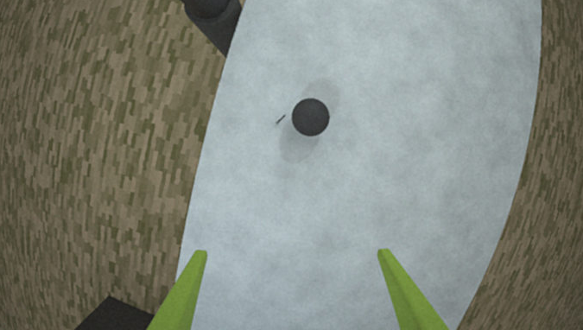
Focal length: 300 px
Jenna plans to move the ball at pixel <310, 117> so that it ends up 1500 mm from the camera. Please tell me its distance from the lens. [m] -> 0.403
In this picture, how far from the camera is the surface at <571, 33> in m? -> 1.33
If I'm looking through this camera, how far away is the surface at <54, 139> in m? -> 1.389
